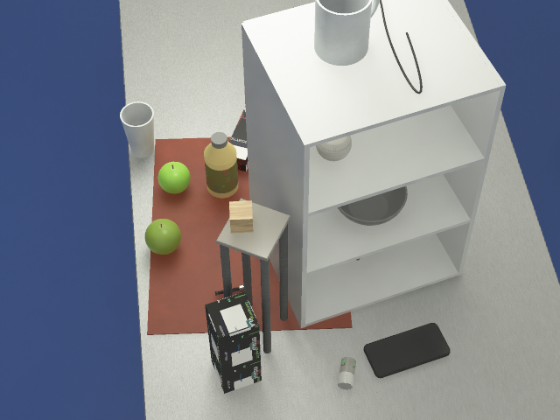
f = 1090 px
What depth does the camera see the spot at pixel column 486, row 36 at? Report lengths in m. 3.3 m
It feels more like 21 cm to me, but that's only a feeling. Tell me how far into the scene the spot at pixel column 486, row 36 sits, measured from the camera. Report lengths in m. 3.3 m
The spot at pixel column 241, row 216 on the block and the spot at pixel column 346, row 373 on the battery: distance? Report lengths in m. 0.37 m
